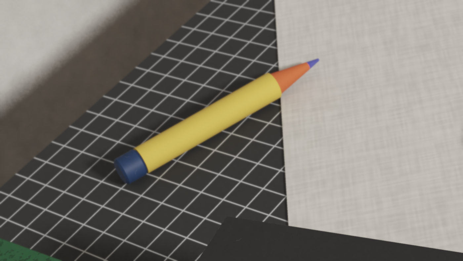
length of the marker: 109 millimetres
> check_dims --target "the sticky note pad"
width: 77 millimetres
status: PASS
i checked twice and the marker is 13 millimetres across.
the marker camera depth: 559 millimetres
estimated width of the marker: 13 millimetres
